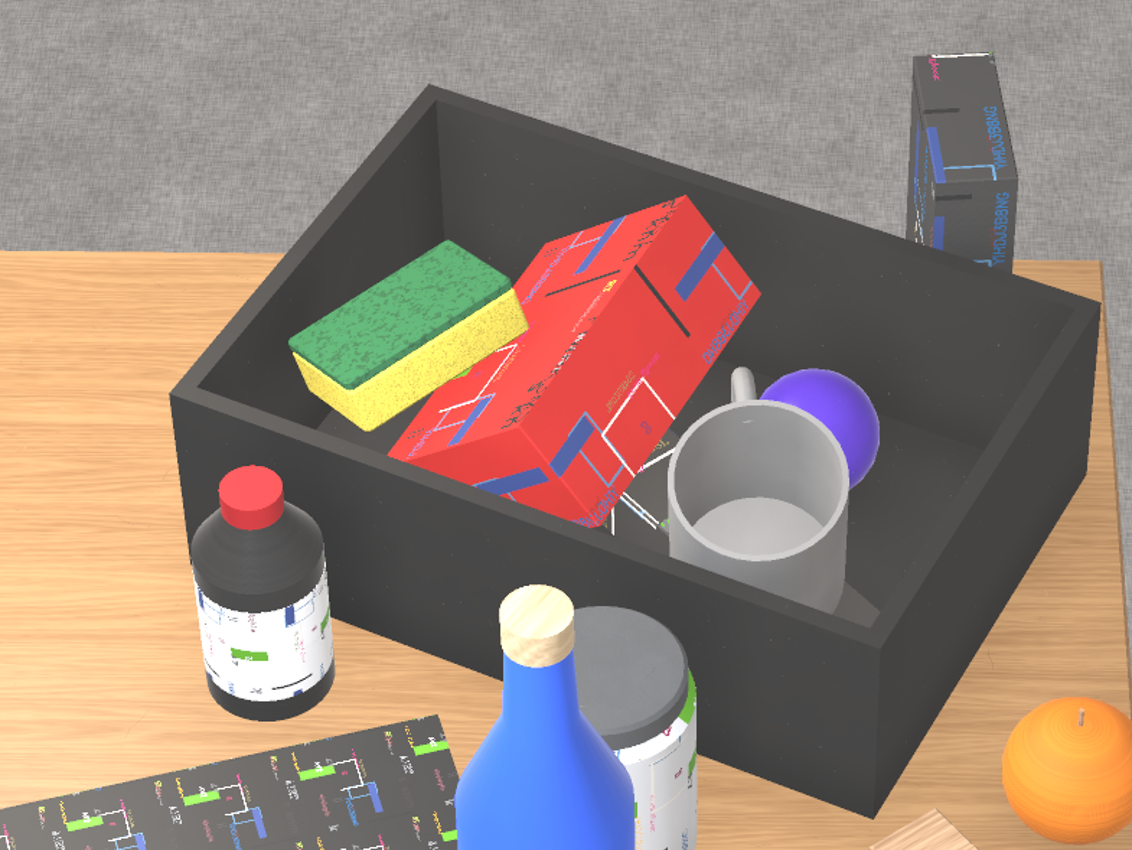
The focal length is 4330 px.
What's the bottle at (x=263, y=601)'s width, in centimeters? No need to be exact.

6 cm

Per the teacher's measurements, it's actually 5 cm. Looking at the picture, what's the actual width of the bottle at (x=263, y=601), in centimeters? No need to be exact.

5 cm

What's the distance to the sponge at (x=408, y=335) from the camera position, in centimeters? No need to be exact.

170 cm

